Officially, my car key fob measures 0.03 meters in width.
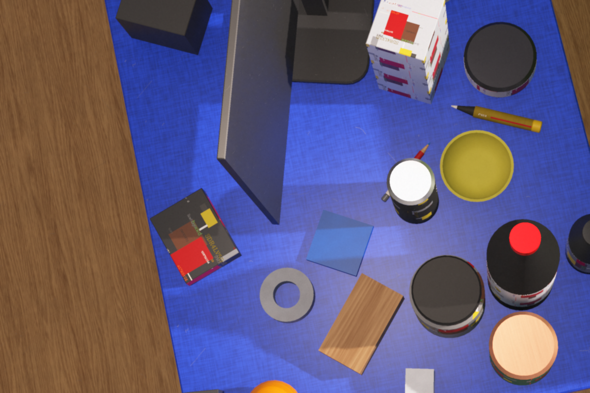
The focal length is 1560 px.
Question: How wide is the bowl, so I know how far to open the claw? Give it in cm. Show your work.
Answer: Distance from the camera ≈ 181.4 cm
Edge pixels: (451, 140), (502, 191)
Size in pixels = √((502 − 451)² + (191 − 140)²) = 72 px
Actual size = distance from the camera × size in pixels / focal length = 181.4 × 72 / 1560 = 8.4 cm
